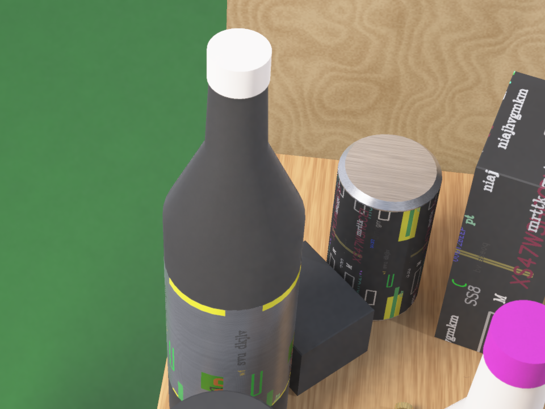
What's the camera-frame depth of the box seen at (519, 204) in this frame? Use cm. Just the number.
71.8

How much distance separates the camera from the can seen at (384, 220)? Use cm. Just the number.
76.2

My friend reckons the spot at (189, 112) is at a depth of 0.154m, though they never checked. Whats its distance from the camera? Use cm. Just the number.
195.7

